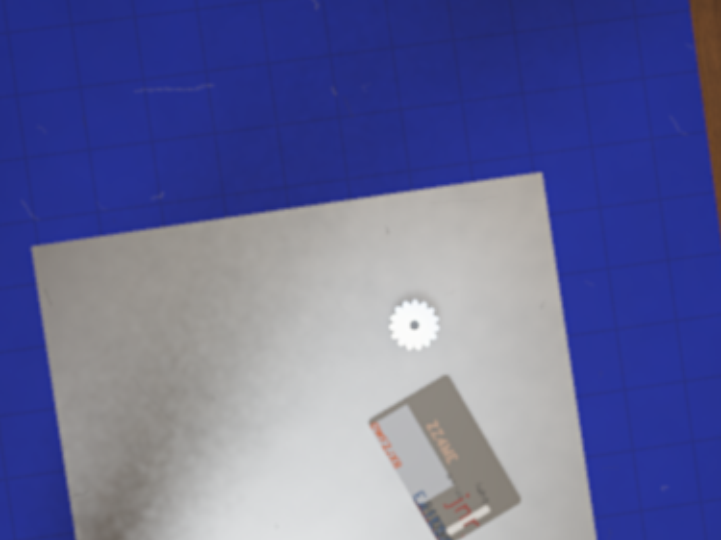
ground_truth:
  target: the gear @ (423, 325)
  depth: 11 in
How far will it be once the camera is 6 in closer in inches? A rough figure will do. 5
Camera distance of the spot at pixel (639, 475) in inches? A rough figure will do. 11
